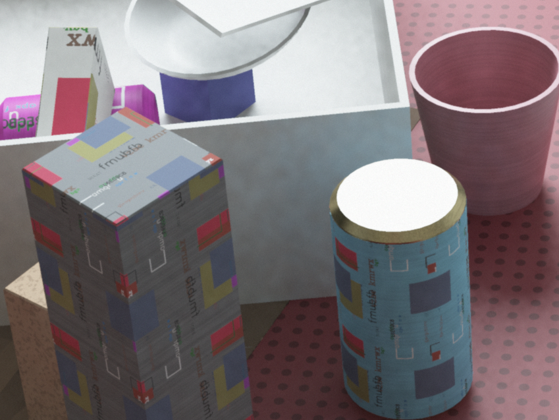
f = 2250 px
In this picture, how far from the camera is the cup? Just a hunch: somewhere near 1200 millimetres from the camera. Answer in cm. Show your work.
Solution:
True size ≈ 7.5 cm
Edge pixels: (424, 136), (558, 103)
Size in the image = sqrt((558 - 424)^2 + (136 - 103)^2) = 138 px
Depth = focal length * true size / size in the image = 2250 * 7.5 / 138 = 122.3 cm
